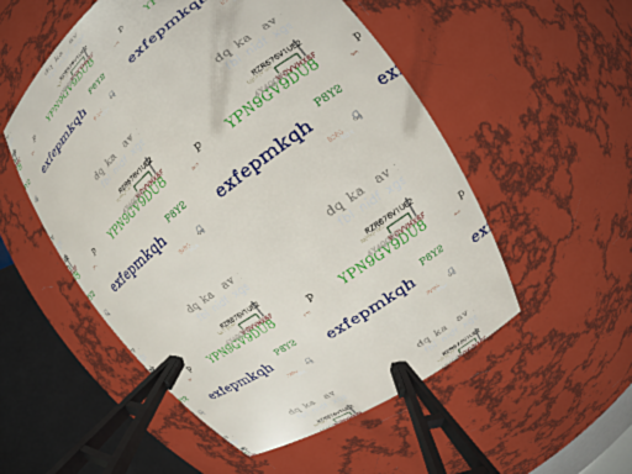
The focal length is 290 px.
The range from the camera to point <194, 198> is 12.6 centimeters.
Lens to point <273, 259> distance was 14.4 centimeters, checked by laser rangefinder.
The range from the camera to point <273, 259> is 14.4 centimeters.
